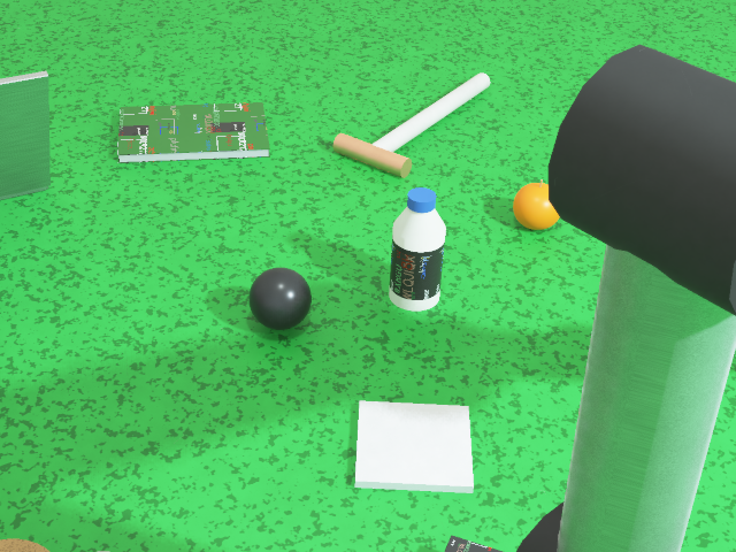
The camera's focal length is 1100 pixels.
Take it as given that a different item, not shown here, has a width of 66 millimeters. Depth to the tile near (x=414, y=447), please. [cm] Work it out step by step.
Real size ≈ 10.6 cm
Edges: (358, 444), (470, 449)
Size in the image = √((470 − 358)² + (449 − 444)²) = 112 px
Distance = focal length × real size / size in the image = 1100 × 10.6 / 112 = 104.1 cm
